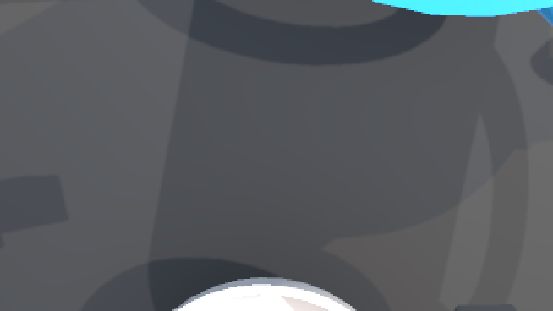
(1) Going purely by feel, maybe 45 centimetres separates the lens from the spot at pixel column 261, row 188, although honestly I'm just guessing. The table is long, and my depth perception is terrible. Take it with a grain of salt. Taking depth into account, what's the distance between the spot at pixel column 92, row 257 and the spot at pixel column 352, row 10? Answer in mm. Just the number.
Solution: 109
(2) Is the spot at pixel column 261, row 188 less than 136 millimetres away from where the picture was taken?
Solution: No.
